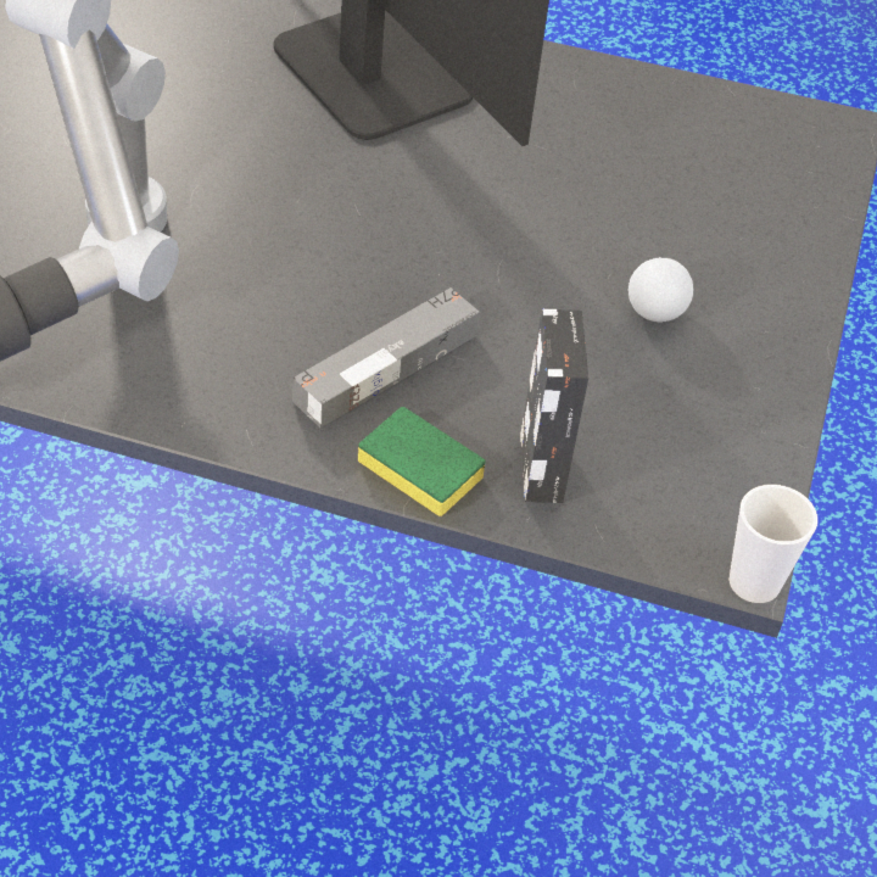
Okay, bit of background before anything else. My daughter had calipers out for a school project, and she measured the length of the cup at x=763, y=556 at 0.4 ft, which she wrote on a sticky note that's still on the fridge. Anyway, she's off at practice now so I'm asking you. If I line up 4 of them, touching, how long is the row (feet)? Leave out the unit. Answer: 1.6
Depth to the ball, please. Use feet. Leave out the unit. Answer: 6.8
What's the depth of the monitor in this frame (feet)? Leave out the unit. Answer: 7.9
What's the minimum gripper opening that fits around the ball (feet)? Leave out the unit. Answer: 0.2
